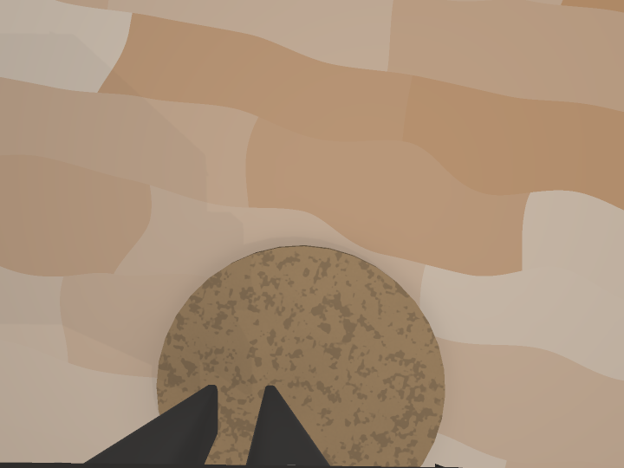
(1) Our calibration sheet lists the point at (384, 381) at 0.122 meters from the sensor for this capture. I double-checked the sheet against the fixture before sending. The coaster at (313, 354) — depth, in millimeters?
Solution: 122
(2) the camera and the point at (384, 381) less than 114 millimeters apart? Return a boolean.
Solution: false
